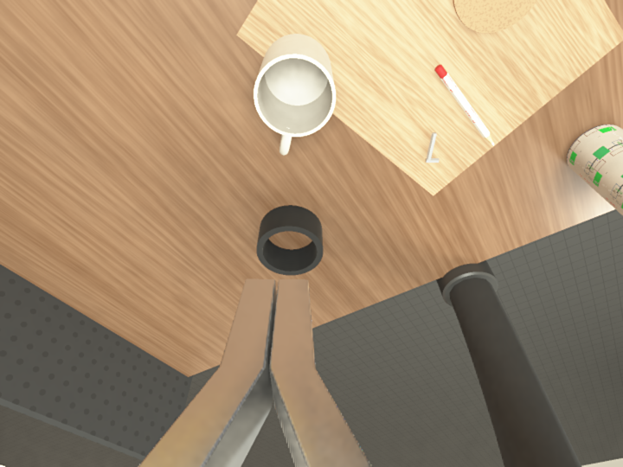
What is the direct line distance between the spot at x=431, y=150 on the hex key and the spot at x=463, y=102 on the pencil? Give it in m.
0.065 m
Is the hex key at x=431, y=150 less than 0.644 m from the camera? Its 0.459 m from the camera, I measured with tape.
yes
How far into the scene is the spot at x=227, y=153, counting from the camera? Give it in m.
0.468 m
